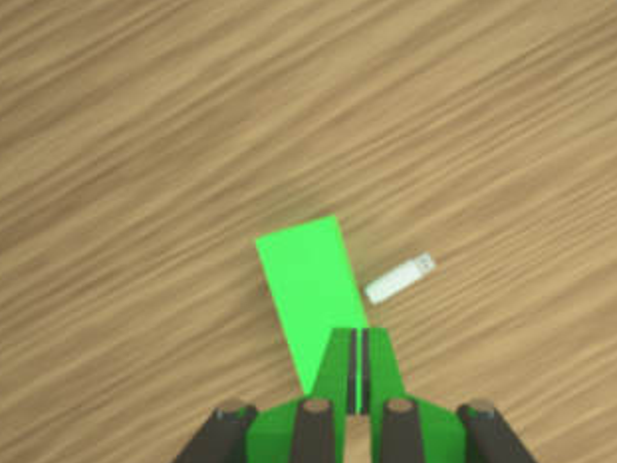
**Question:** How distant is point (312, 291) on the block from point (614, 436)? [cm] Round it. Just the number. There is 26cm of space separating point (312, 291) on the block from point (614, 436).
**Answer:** 26

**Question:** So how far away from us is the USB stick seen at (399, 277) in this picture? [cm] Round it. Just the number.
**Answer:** 30

